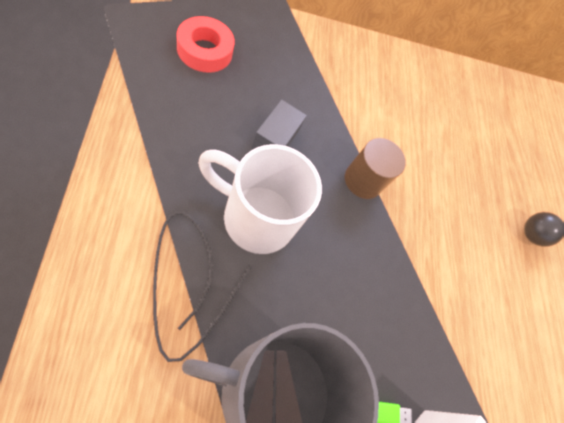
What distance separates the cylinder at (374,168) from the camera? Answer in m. approx. 0.388 m
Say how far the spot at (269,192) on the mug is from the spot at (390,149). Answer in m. approx. 0.129 m
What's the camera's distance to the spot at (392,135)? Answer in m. approx. 0.48 m
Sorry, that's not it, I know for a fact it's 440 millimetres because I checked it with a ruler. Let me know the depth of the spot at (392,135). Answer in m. 0.44 m
